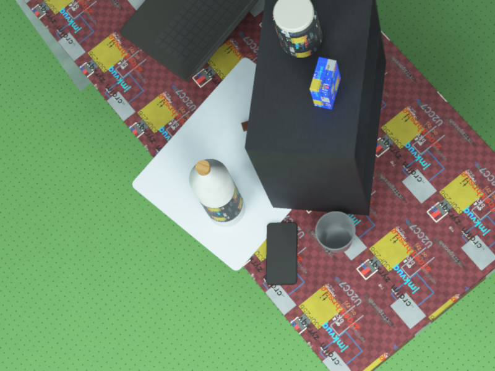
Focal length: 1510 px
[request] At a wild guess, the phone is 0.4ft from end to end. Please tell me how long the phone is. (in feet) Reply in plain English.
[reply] The true length of the phone, not its pixel size, is 0.5ft.
